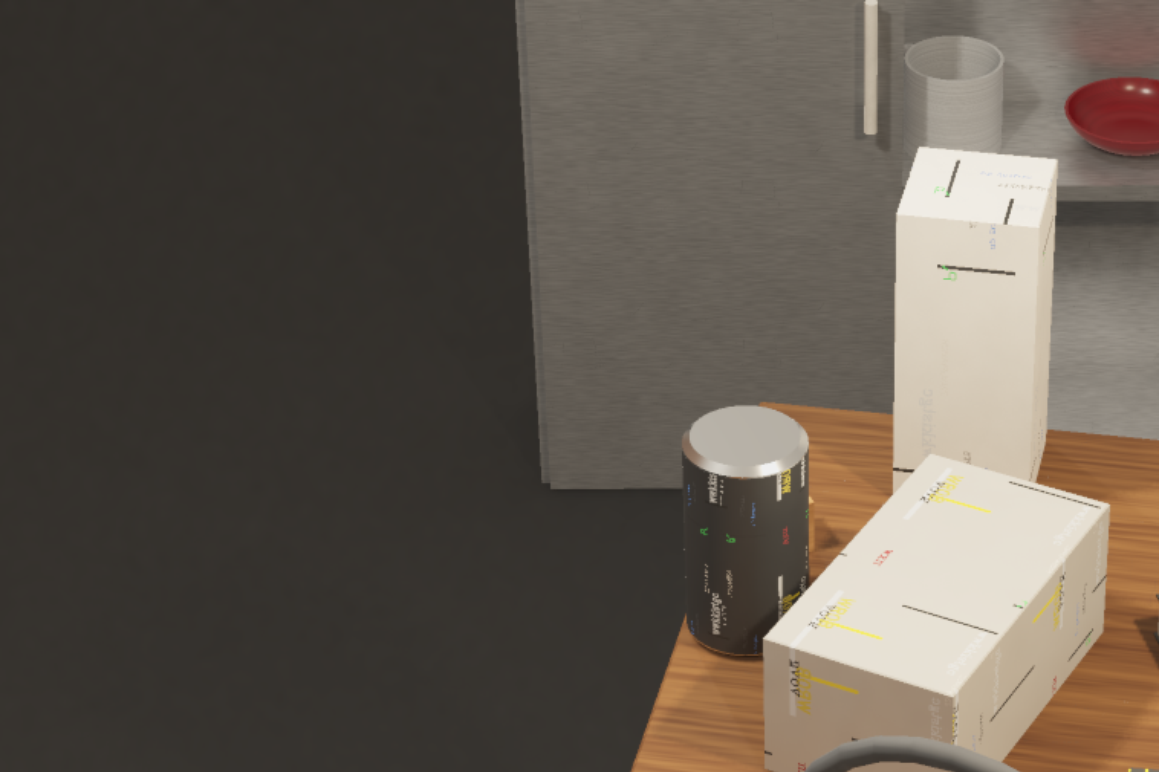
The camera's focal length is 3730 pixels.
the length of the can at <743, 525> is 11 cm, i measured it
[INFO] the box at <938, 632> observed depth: 154 cm
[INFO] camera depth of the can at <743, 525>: 159 cm
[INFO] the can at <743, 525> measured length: 11 cm
